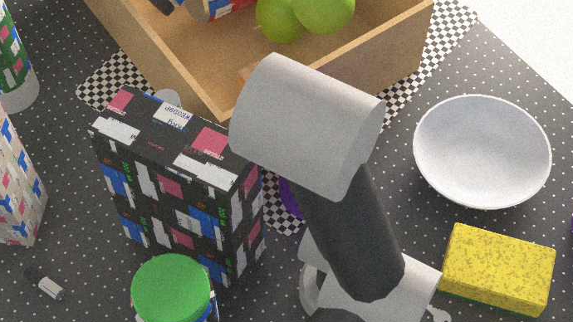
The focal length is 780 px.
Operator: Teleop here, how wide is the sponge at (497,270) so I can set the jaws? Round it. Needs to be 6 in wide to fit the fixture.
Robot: ~3 in
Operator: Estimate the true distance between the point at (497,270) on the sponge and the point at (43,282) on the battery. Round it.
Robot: ~20 in
